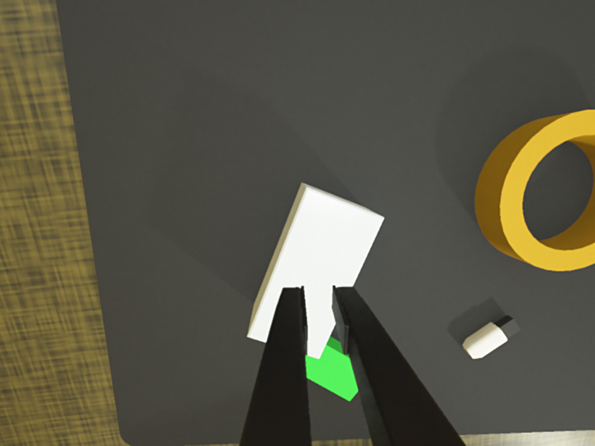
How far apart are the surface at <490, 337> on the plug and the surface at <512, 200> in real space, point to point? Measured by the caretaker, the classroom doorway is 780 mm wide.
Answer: Estimated: 111 mm.
